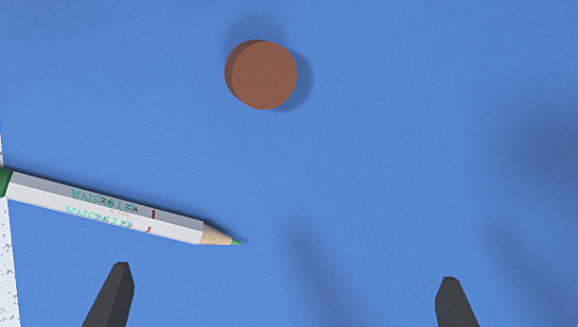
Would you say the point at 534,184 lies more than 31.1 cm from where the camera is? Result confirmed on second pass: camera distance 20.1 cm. No.
